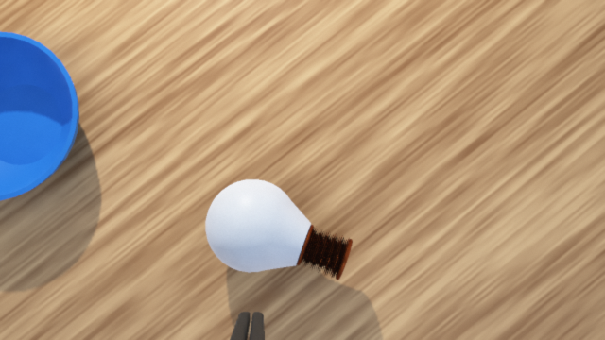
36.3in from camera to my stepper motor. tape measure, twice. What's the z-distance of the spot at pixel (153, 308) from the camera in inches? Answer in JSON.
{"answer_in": 12.2}
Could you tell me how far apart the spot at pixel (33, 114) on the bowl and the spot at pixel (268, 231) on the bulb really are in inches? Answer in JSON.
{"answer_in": 7.3}
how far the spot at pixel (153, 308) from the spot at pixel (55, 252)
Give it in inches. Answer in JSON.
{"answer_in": 2.9}
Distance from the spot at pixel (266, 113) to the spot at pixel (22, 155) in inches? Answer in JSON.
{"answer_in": 6.4}
